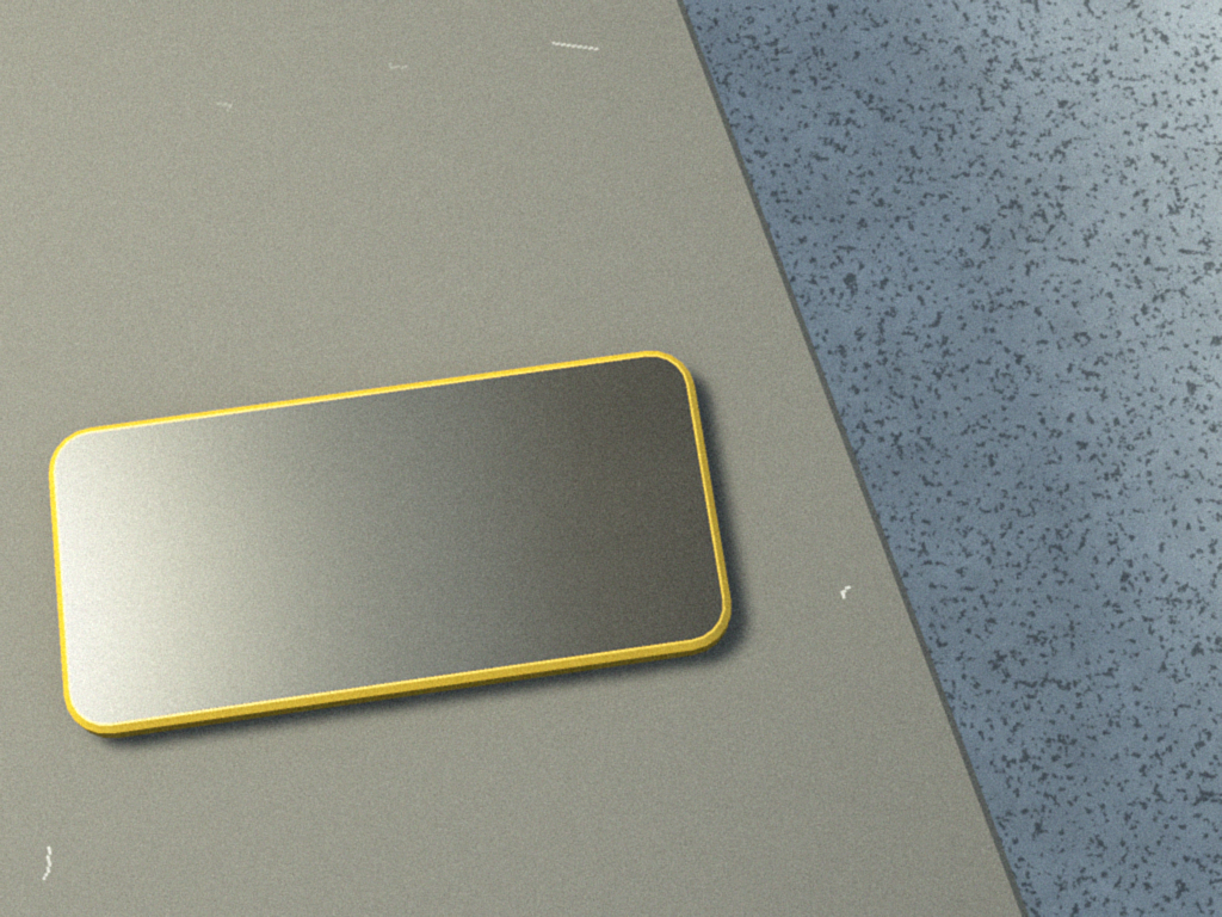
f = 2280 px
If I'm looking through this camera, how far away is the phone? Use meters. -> Somewhere near 0.525 meters.
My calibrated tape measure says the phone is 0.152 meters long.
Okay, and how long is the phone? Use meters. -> It's 0.152 meters long.
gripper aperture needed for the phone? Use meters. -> 0.074 meters wide.
